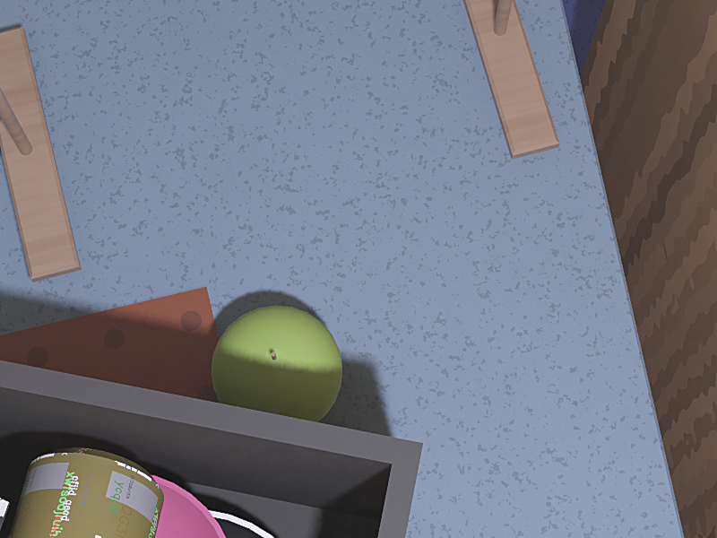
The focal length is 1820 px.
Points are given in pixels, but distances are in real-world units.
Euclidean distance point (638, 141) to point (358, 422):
475 millimeters
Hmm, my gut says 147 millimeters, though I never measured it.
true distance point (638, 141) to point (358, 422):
475 millimeters
